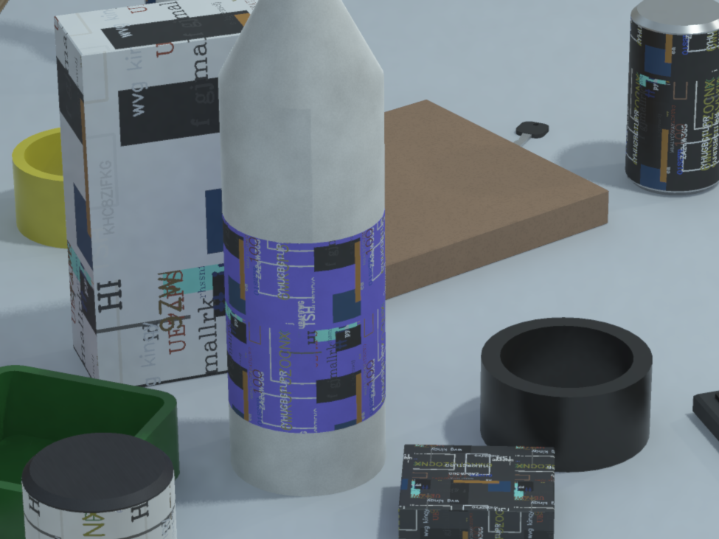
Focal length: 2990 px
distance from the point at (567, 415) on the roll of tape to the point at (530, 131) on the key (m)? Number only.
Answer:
0.47
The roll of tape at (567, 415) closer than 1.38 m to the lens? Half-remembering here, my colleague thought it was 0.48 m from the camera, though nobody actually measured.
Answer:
no
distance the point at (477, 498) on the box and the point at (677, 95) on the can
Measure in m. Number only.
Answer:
0.47
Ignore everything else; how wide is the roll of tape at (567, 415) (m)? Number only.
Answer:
0.1
